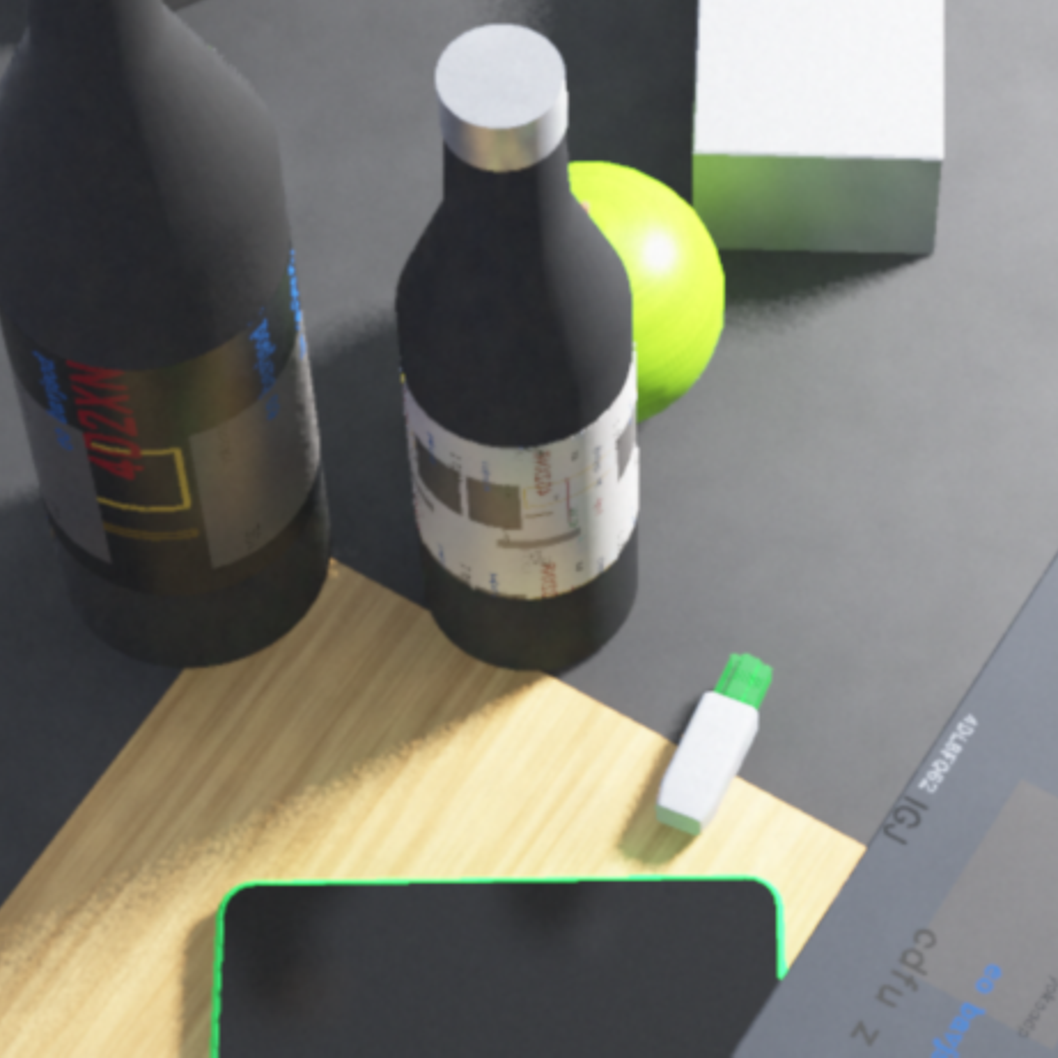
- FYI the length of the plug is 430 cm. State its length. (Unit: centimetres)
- That 430 cm doesn't fit this picture. I'd estimate 5.3 cm.
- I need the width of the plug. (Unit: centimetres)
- 1.7 cm
